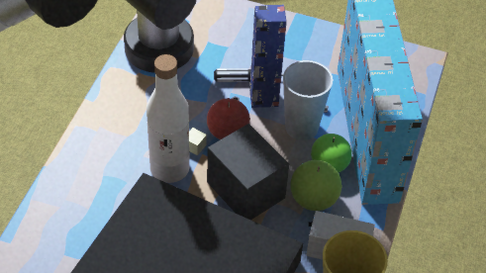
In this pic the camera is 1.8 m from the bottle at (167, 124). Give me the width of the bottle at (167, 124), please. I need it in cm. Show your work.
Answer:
Distance = 180.0 cm (your figure)
Edge pixels: (146, 118), (188, 118)
Size in pixels = 188 - 146 = 42 px
Focal length ≈ 970 px
Actual size = distance * size in pixels / focal length = 180.0 * 42 / 970 = 7.8 cm
